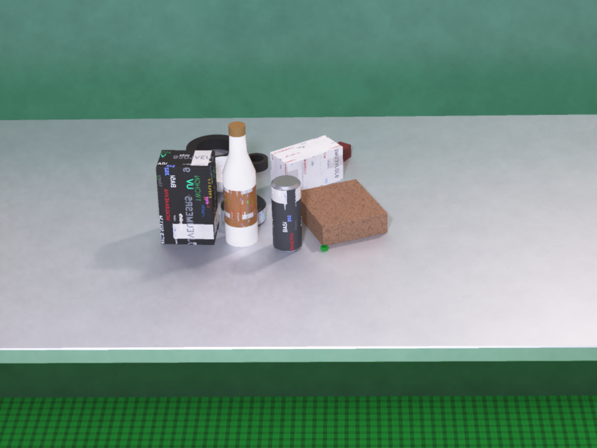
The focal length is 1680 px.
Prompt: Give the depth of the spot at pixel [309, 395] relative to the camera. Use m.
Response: 4.06

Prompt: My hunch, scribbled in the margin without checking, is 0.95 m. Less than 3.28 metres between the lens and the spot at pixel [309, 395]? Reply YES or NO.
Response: NO.

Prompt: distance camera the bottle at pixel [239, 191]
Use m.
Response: 2.99

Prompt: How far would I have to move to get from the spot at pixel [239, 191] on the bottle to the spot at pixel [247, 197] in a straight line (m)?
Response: 0.02

